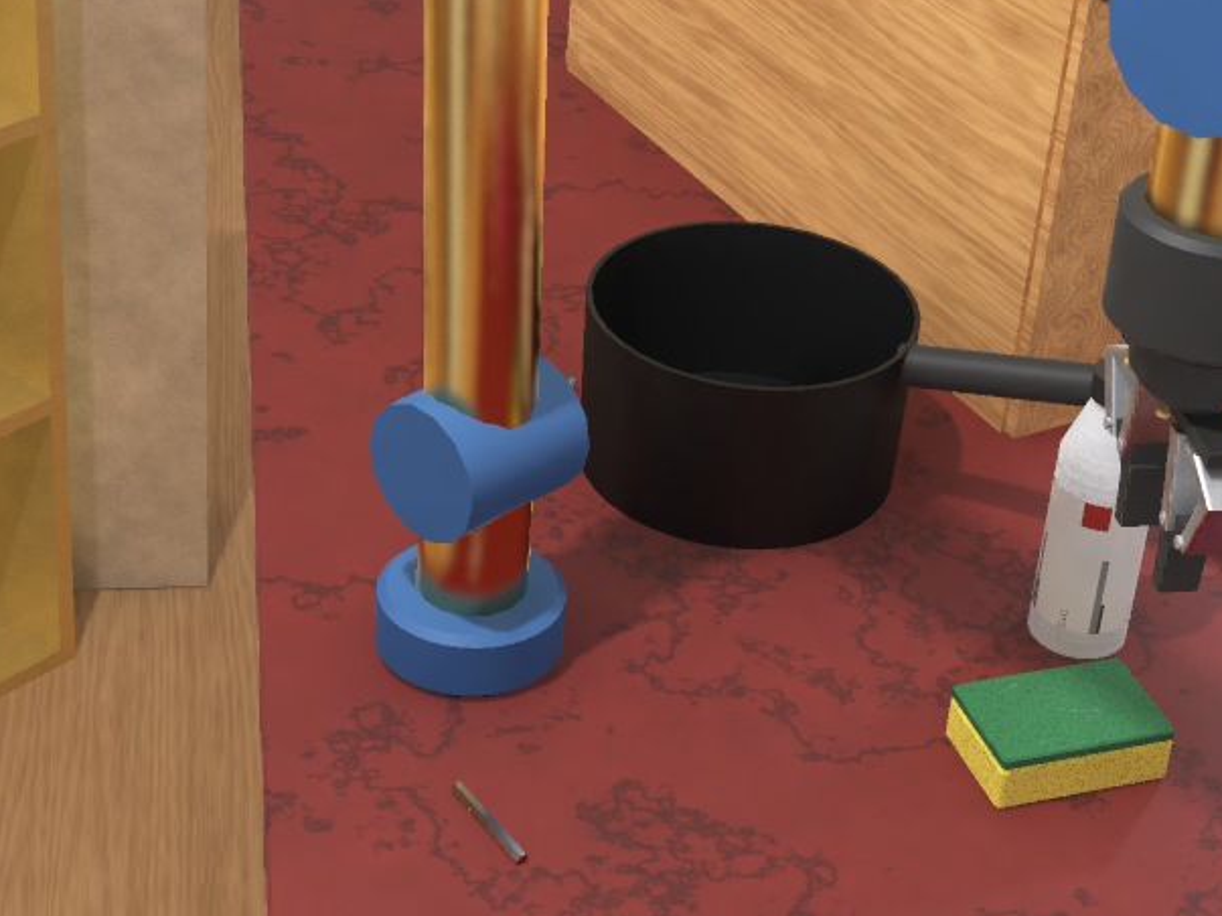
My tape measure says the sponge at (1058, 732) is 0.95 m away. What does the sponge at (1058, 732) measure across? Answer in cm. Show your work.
Distance: about 95.0 cm, as given
Edges: (1049, 670), (1072, 793)
Apparent span = sqrt((1072 - 1049)^2 + (793 - 670)^2) = 125 px
Focal length: about 2750 px
Real span = distance * apparent span / focal length = 95.0 * 125 / 2750 = 4.3 cm
